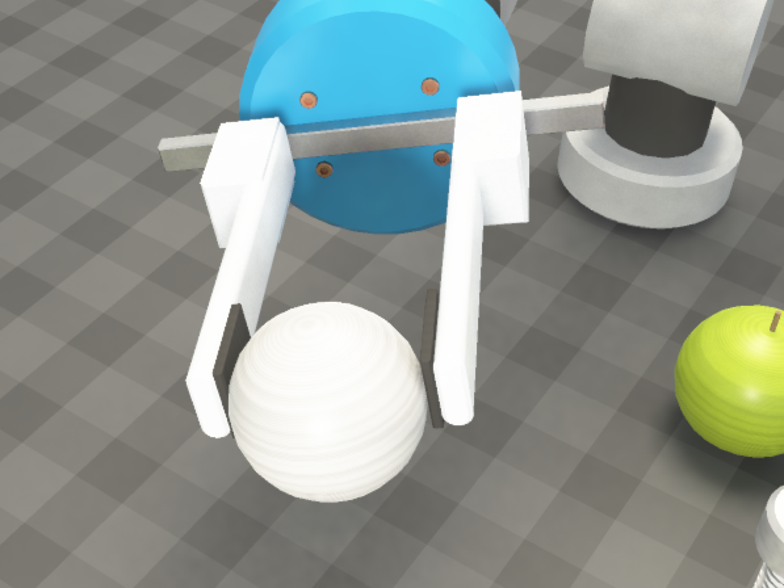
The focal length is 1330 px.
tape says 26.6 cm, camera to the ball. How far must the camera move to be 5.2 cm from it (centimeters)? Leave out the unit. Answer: 21.4
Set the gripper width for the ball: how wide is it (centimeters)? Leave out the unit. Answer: 4.1
